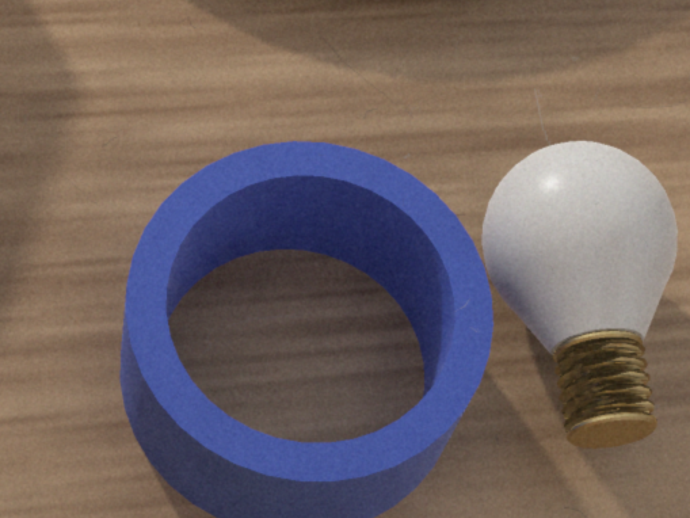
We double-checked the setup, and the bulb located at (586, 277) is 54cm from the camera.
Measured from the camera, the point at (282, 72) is 60.8cm away.
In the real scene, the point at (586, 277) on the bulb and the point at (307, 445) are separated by 9.2cm, point to point.
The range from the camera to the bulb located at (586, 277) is 54cm.
